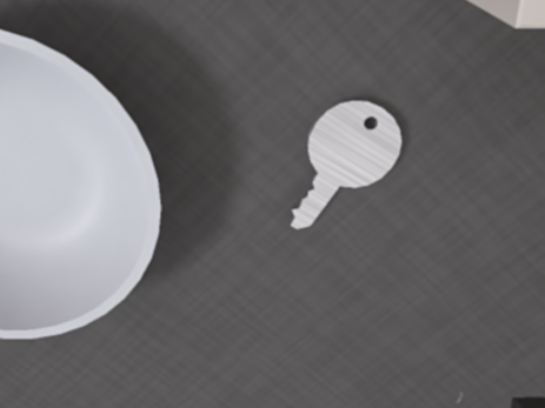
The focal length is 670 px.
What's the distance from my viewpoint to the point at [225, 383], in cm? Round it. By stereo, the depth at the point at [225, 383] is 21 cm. 21 cm
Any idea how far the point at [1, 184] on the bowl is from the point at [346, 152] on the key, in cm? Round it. approximately 9 cm
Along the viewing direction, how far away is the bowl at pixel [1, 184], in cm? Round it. approximately 17 cm
